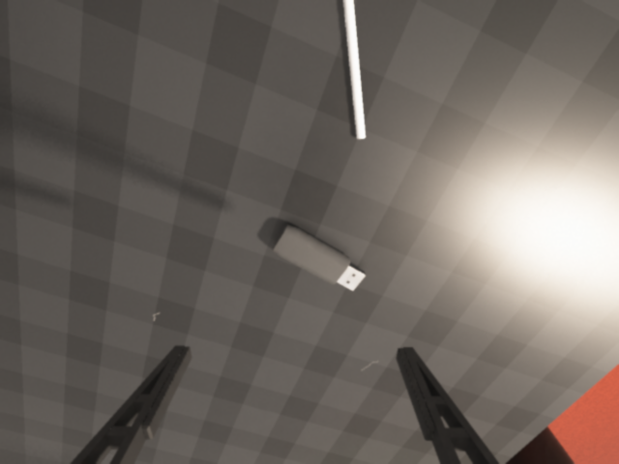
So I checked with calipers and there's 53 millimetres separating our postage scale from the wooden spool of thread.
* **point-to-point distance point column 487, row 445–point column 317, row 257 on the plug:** 218 millimetres
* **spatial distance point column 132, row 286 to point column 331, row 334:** 124 millimetres
